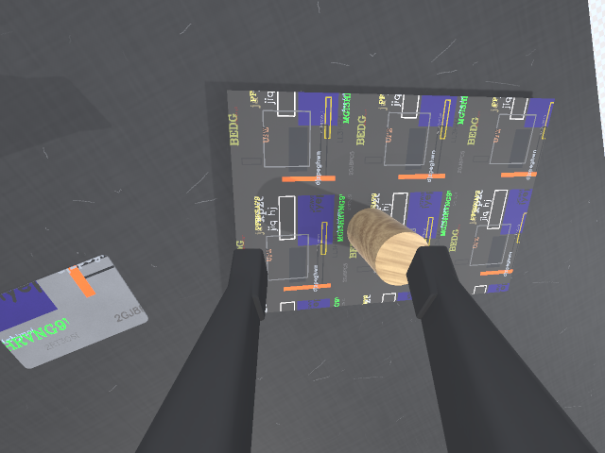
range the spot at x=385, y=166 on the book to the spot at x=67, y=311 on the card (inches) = 8.8
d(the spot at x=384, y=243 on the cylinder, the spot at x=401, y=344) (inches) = 5.5
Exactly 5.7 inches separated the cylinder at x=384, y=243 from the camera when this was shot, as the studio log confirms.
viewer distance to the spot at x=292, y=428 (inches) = 9.6
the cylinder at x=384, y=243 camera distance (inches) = 5.7
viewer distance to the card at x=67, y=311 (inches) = 7.2
